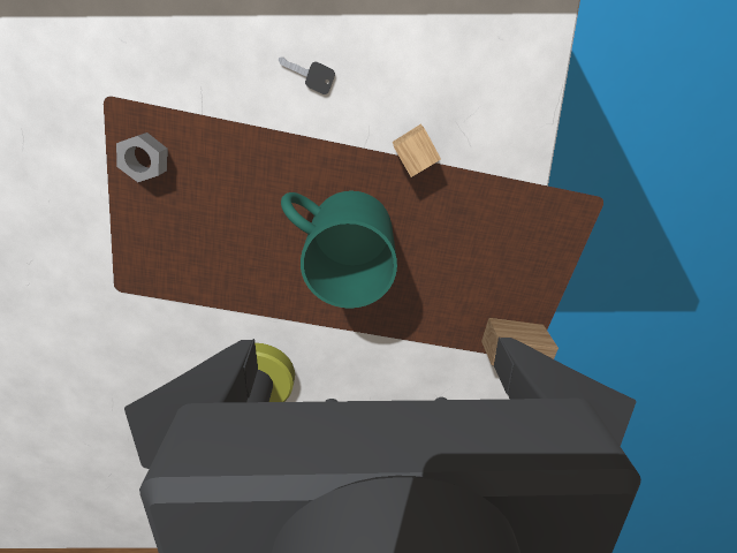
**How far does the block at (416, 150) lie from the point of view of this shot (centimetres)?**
40 centimeters, roughly.

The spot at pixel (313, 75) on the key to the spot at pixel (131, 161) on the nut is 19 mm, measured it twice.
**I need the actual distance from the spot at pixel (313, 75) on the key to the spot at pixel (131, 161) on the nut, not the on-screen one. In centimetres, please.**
19 mm can't be right. It looks like about 19 centimeters.

